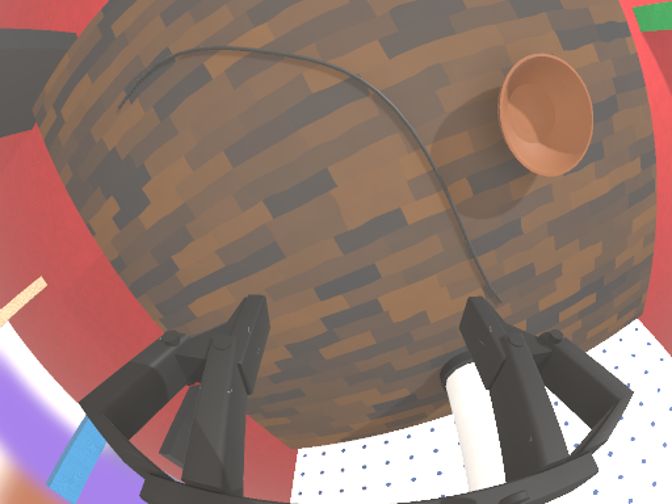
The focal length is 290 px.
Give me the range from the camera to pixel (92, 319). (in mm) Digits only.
1641
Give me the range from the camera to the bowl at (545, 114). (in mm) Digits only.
237
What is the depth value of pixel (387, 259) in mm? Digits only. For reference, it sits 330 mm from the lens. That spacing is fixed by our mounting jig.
330
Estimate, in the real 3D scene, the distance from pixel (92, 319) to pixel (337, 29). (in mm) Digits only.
2434
